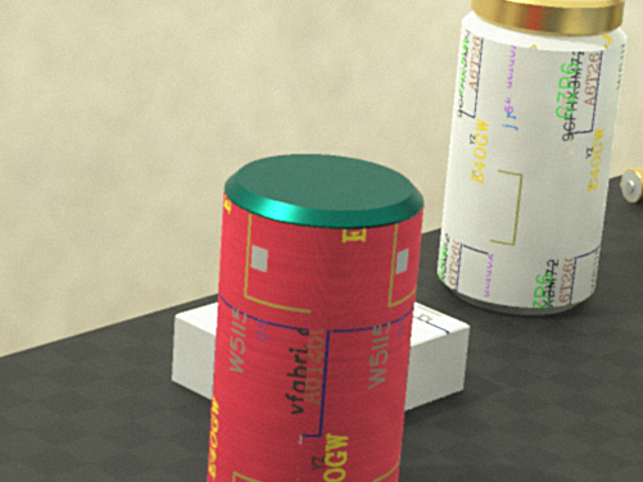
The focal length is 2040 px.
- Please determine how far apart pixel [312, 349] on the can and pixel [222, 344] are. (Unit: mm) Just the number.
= 36
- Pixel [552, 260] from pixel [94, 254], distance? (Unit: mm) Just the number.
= 421
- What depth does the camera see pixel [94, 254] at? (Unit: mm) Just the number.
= 1238
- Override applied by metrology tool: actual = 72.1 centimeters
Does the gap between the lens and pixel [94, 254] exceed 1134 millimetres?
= No.
